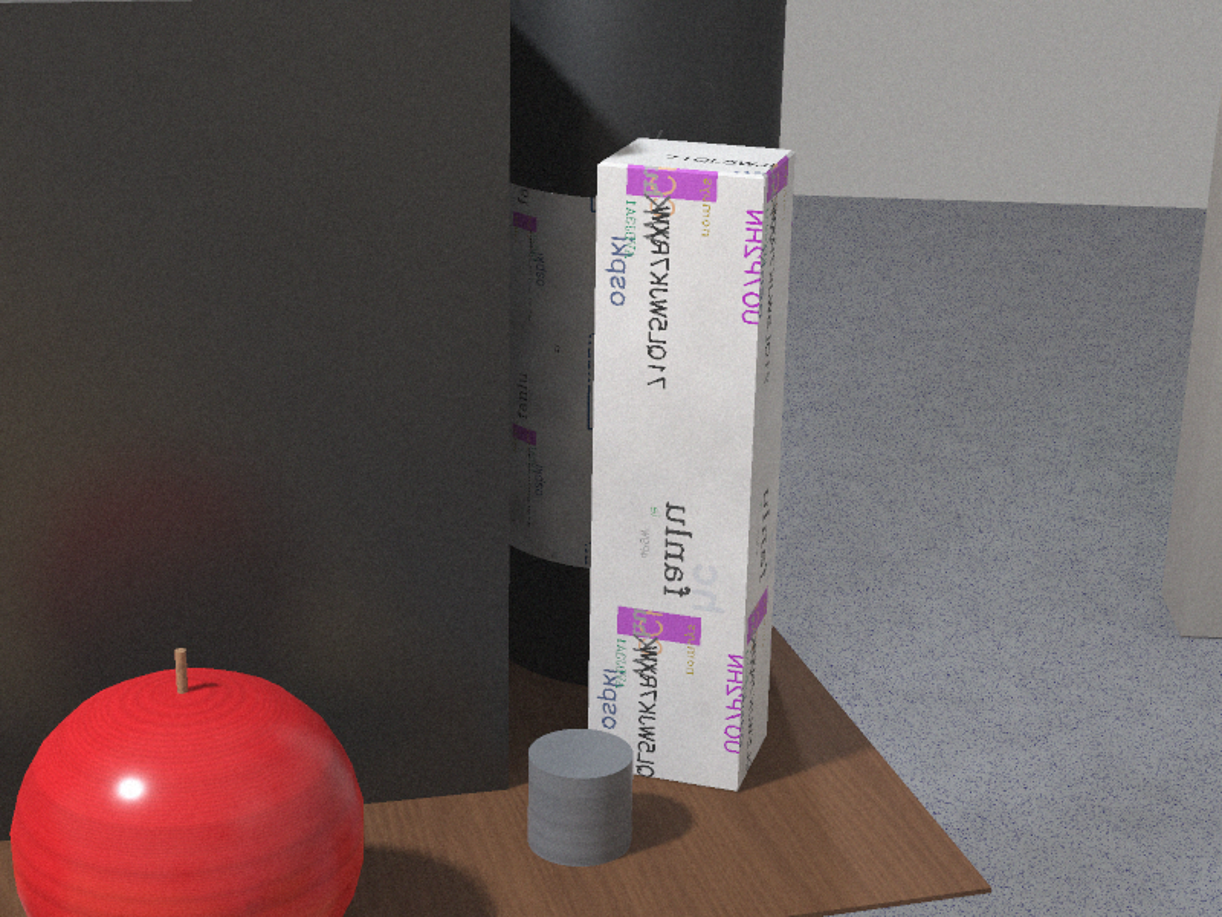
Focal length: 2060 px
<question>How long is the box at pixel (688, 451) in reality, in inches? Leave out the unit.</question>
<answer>7.1</answer>
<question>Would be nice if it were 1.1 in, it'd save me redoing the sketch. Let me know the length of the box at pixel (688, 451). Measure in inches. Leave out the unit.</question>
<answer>7.1</answer>
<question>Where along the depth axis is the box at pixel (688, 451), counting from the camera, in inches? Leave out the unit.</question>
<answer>21.8</answer>
